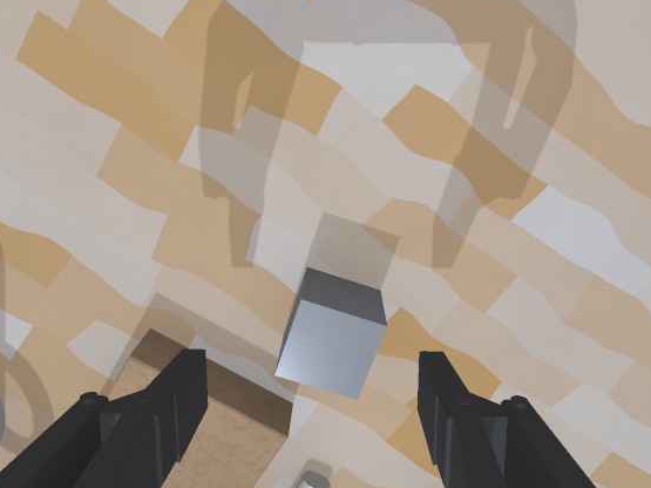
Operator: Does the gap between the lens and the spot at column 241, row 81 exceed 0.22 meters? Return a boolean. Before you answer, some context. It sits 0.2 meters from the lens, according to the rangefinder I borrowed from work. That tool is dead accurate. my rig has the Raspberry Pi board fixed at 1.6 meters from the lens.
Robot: False
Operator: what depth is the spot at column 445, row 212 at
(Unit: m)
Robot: 0.21 meters
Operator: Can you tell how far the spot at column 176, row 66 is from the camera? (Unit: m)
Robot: 0.2 meters
